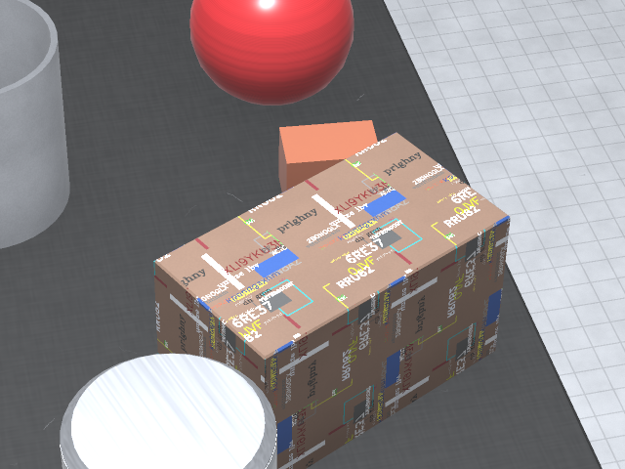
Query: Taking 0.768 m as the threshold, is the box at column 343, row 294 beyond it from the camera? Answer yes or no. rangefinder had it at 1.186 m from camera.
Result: Yes.
